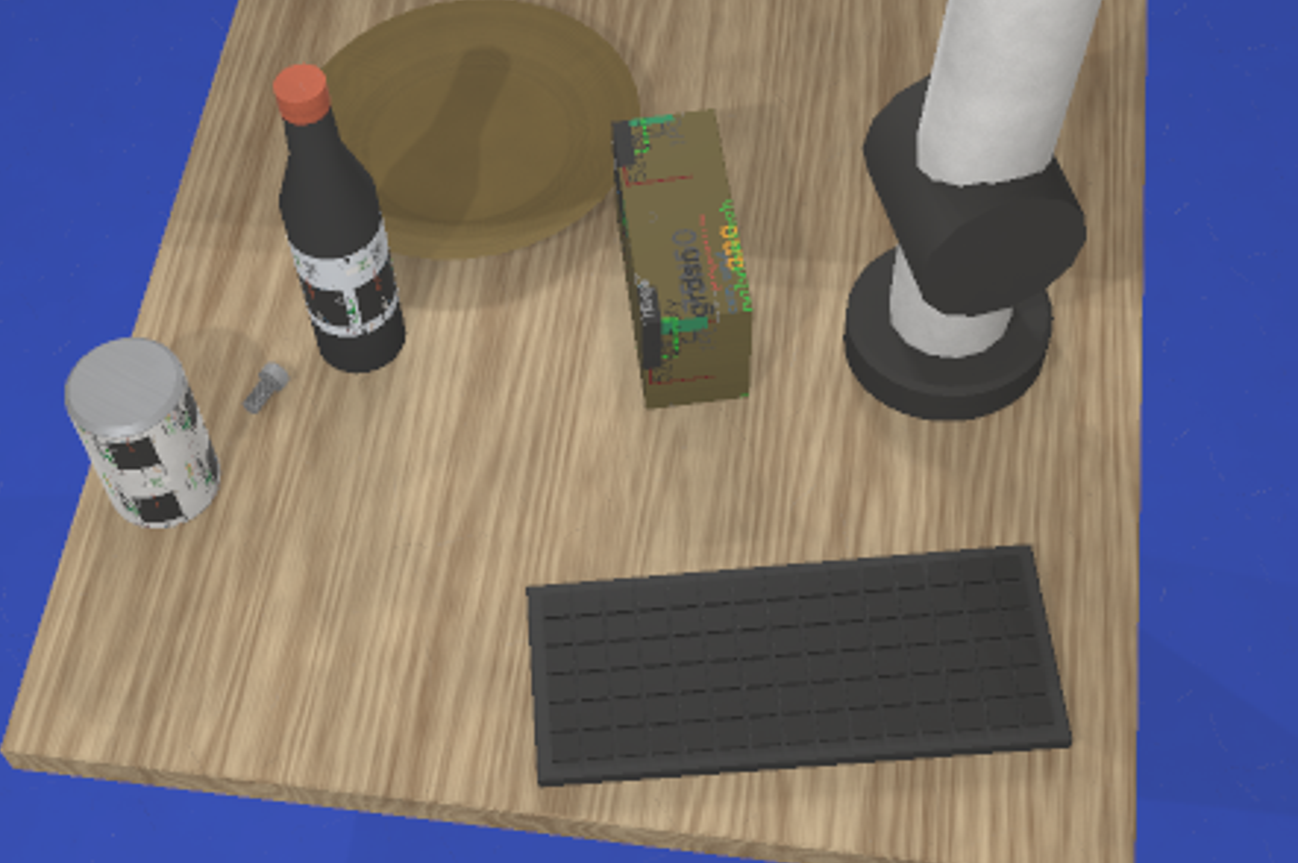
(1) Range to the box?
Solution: 115.7 cm
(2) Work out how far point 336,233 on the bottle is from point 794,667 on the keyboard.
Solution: 37.6 cm
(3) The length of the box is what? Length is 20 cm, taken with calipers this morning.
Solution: 20 cm
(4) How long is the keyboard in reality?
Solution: 32.2 cm
